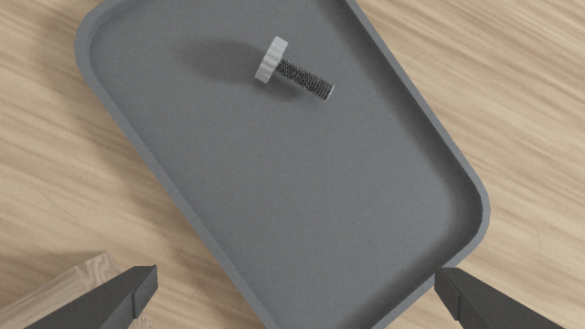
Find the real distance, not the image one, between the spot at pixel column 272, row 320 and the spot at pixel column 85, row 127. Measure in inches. 5.4
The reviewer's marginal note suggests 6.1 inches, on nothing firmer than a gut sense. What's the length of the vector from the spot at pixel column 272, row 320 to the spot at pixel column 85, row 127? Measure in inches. 5.4
